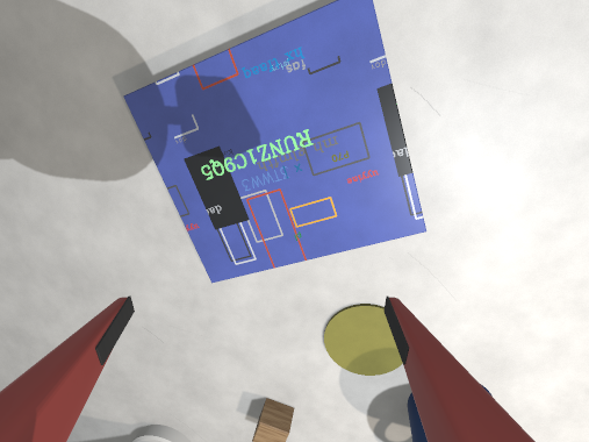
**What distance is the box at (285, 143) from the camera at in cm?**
About 28.4 centimeters

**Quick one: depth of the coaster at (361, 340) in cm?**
About 36.1 centimeters

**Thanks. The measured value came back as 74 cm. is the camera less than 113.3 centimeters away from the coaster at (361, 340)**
Yes

